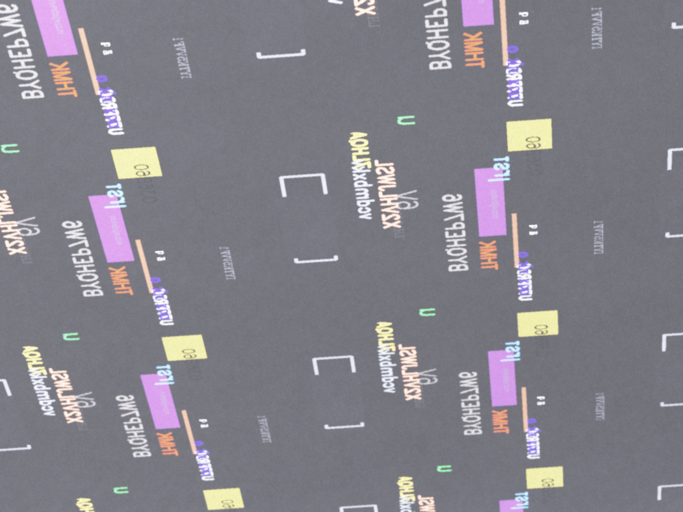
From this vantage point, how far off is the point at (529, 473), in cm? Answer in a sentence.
The point at (529, 473) is at a depth of 71.7 cm.
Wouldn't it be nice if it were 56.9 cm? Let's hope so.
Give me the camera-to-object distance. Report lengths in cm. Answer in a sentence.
Seen from the camera, the point at (529, 473) lies at a depth of 71.7 cm.
